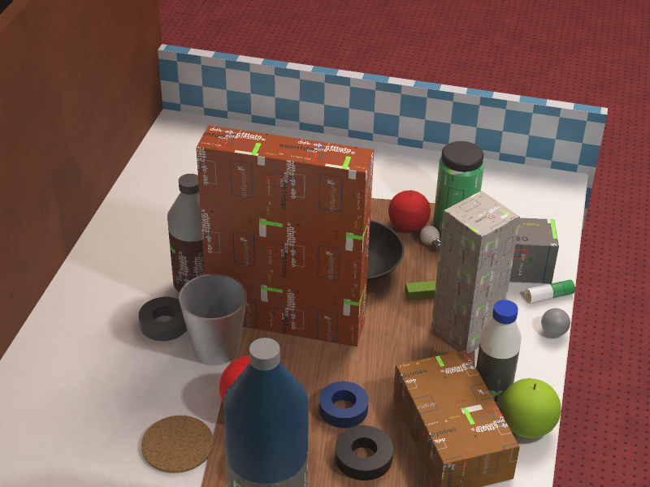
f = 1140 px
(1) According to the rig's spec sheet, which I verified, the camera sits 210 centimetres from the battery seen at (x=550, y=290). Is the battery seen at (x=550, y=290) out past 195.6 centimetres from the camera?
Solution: yes
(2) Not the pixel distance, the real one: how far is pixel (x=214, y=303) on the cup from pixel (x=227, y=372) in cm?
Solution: 18.6 centimetres
